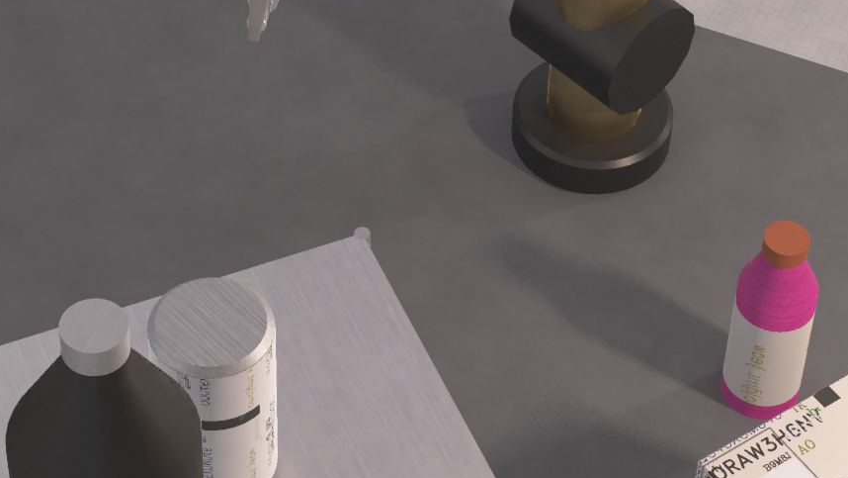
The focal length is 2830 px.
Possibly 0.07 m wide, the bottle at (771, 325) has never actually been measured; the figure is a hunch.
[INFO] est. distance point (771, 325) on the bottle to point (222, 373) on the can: 0.55 m
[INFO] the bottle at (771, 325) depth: 1.86 m
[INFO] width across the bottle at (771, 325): 0.05 m
